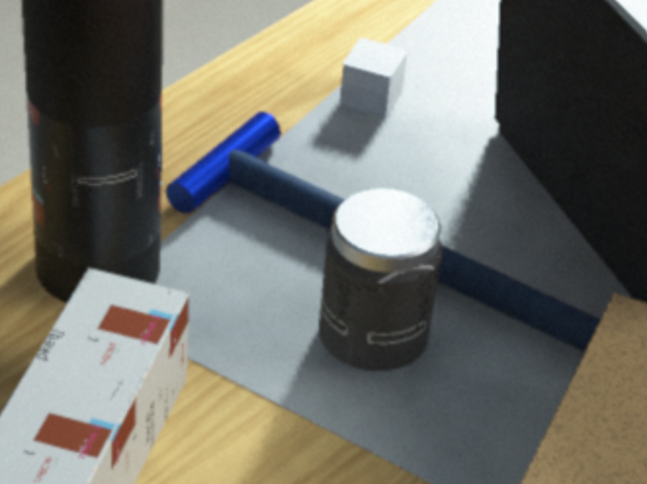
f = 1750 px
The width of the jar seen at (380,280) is 7 centimeters.
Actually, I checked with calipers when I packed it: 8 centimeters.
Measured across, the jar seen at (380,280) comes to 8 centimeters.
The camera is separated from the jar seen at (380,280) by 122 centimeters.
